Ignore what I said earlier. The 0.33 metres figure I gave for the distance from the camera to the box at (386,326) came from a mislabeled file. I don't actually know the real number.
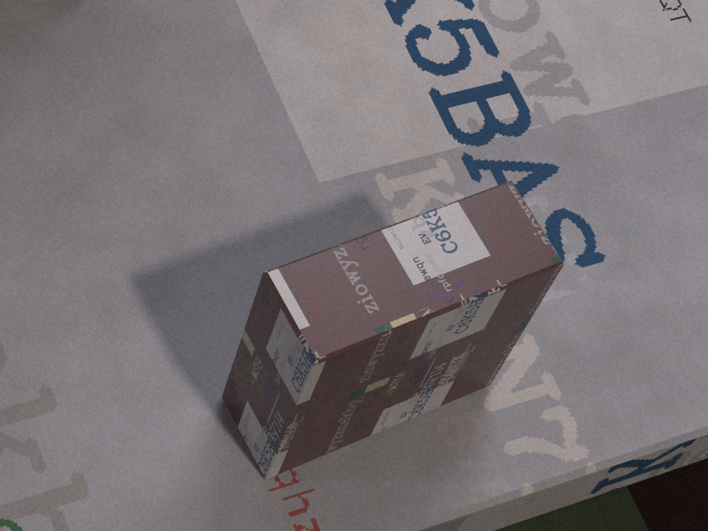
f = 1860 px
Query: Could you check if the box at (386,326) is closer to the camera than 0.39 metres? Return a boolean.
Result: false
